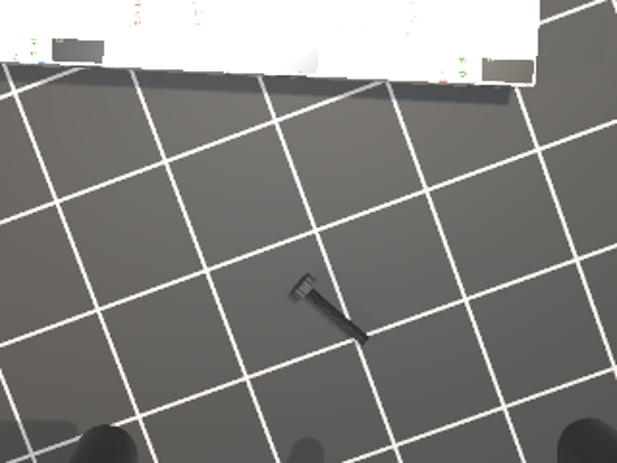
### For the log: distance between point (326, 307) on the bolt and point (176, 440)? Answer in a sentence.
It comes to 8.9 centimetres.

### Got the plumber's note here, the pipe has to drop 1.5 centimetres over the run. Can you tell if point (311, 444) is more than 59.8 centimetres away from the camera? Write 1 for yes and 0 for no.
0

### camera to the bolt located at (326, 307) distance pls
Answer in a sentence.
That's 36 centimetres.

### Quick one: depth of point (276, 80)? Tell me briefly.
35.2 centimetres or so.

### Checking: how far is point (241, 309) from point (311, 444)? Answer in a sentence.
The distance is about 6.6 centimetres.

